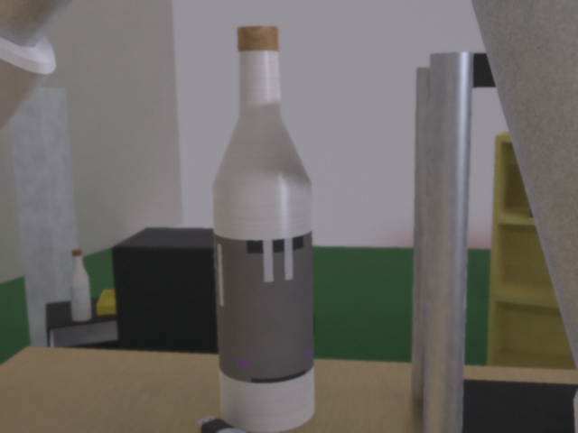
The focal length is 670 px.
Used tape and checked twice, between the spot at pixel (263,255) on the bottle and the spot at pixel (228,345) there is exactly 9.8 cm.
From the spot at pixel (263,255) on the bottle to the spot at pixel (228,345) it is 9.8 cm.
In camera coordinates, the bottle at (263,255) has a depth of 59.9 cm.
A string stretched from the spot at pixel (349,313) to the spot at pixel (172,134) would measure 361.8 cm.
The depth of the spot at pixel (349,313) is 436.6 cm.
